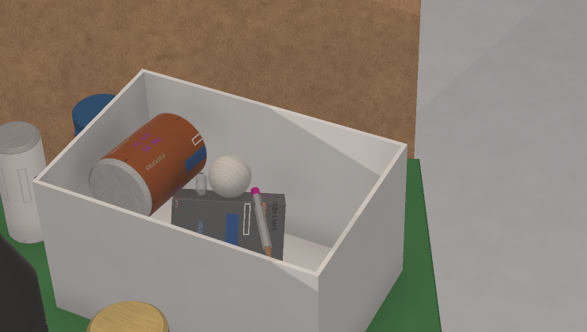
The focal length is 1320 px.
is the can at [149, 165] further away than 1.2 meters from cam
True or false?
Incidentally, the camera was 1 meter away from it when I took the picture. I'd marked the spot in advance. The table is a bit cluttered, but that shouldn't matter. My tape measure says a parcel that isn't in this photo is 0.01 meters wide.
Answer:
False.
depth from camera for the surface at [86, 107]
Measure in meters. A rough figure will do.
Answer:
About 1.1 meters.
